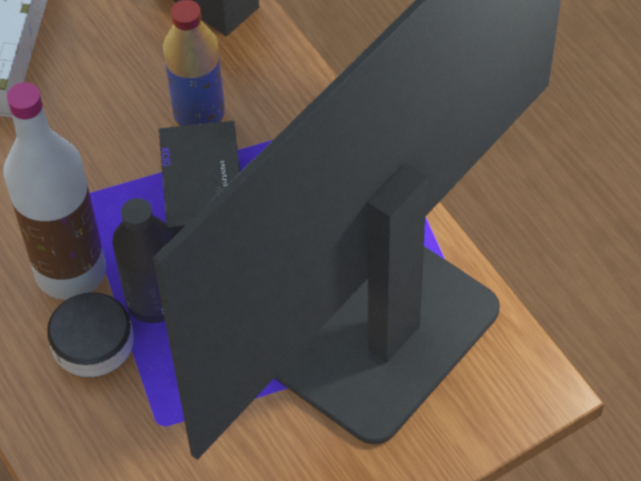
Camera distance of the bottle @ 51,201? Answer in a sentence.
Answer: It's about 1.7 meters away.
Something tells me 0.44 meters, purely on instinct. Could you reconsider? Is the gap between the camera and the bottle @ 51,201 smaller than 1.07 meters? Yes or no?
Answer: No
